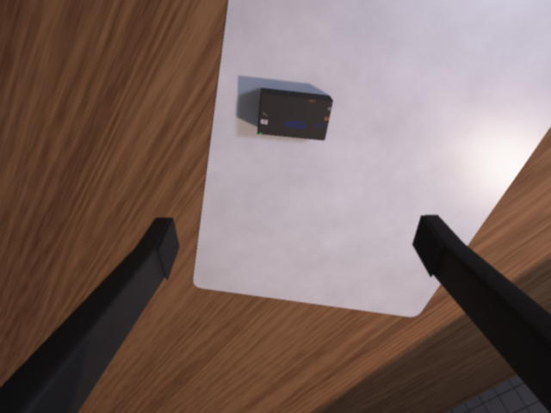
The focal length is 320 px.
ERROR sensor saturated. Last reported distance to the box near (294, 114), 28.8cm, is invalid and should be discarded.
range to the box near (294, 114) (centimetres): 29.2
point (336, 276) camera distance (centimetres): 43.1
